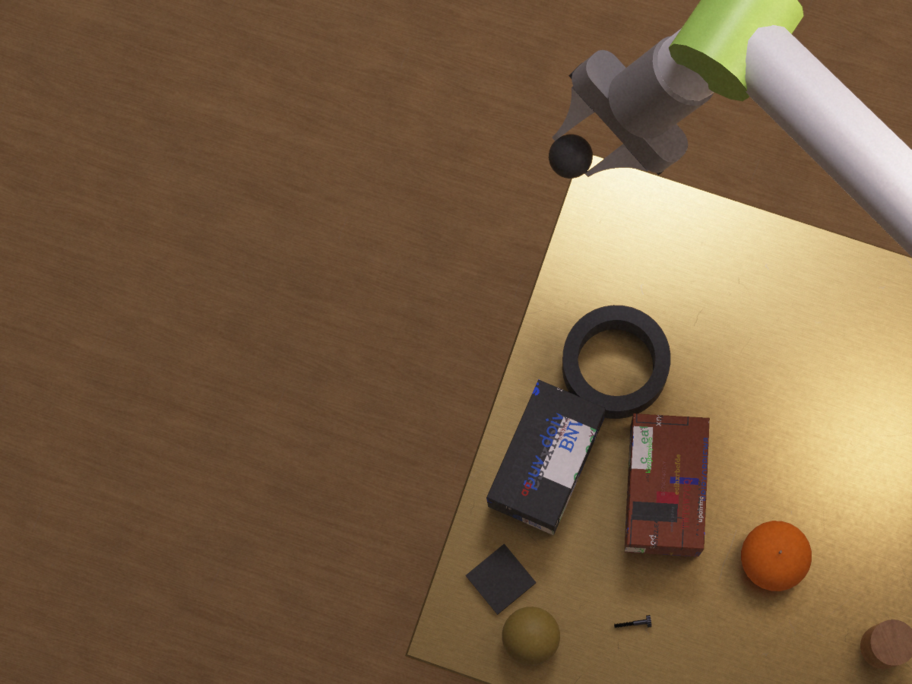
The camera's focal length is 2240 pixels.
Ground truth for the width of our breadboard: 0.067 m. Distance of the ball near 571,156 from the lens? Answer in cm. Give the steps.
Real size ≈ 3.9 cm
Endpoints: (549, 156), (592, 156)
Size in the image = 592 - 549 = 43 px
Depth = focal length · real size / size in the image = 2240 · 3.9 / 43 = 203.2 cm
